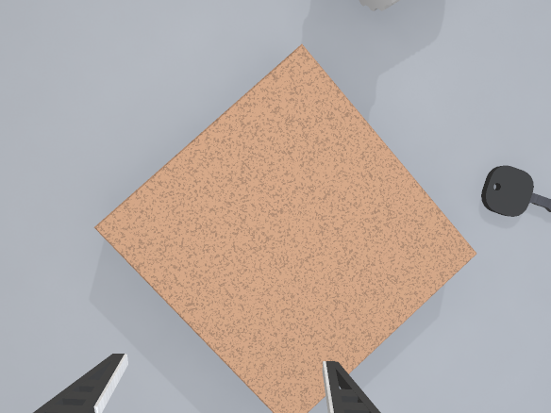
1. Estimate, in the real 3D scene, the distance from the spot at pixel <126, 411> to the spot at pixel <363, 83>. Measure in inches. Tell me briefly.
Looks like 8.1 in.
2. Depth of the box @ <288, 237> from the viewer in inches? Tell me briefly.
Close to 6.8 in.
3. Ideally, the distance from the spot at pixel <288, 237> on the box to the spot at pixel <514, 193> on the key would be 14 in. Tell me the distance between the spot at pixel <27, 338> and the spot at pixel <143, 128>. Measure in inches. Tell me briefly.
Looks like 4.6 in.
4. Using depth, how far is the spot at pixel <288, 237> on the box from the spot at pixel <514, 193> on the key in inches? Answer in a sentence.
The distance is about 5 in.
